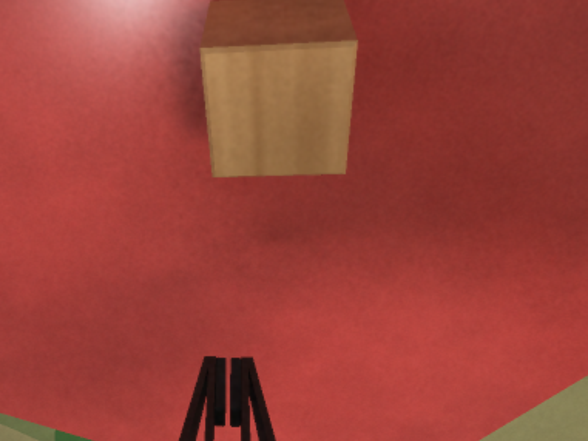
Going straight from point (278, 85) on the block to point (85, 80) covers 51 mm.
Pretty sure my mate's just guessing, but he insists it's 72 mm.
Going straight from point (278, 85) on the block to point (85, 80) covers 51 mm.
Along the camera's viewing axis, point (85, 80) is 121 mm out.
